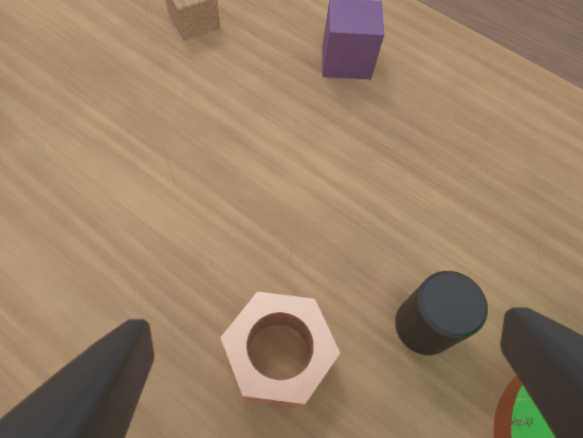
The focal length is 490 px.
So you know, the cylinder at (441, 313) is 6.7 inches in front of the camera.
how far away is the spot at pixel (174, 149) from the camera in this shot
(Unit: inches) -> 9.2
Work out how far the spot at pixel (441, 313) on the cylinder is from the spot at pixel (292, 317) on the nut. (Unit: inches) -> 2.1
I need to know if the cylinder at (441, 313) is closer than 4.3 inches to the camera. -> nope
